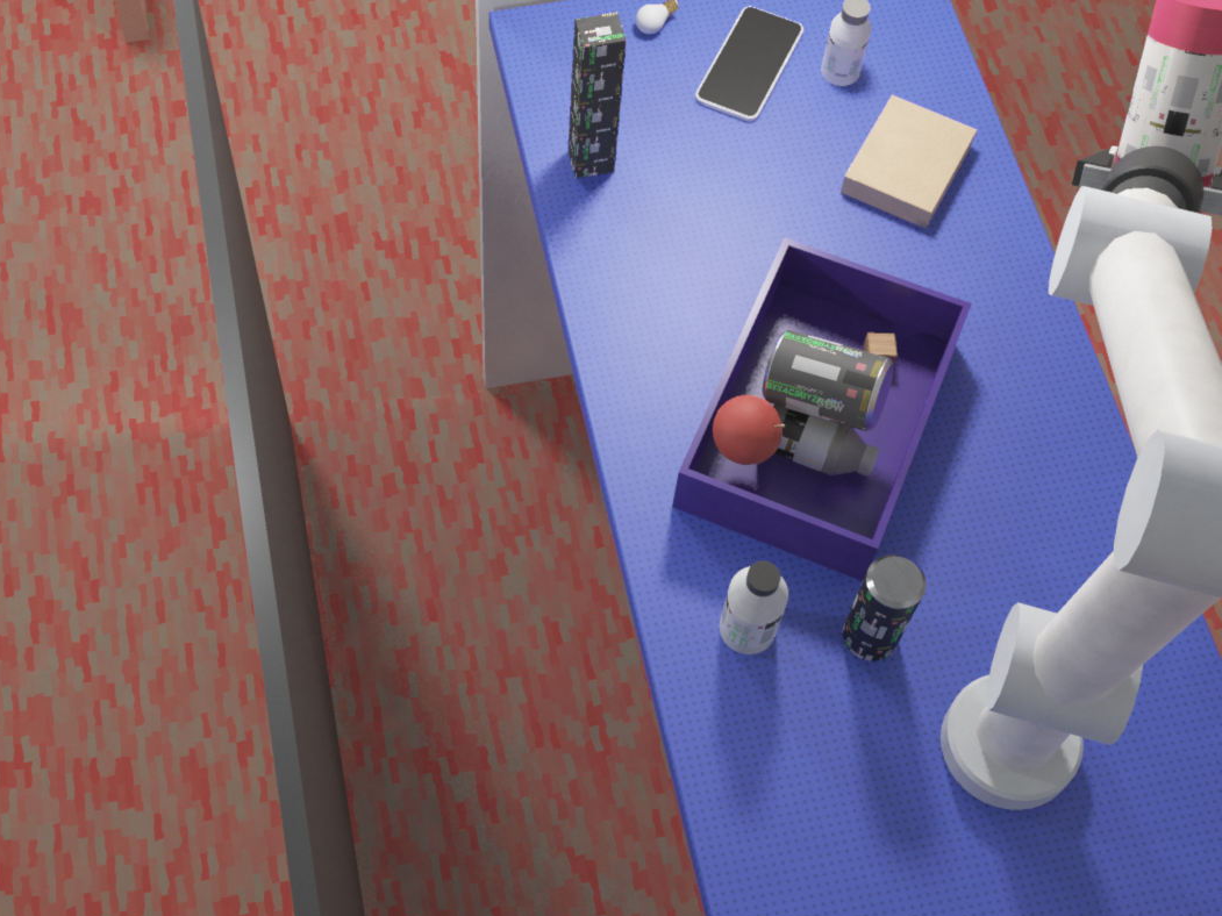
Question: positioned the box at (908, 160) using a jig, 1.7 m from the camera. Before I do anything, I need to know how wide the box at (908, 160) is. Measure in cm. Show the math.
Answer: Distance = 170.0 cm (as stated)
Opposite edges: (864, 142), (953, 180)
Apparent size = √((953 − 864)² + (180 − 142)²) = 97 px
Focal length ≈ 1740 px
Real size = distance × apparent size / focal length = 170.0 × 97 / 1740 = 9.5 cm
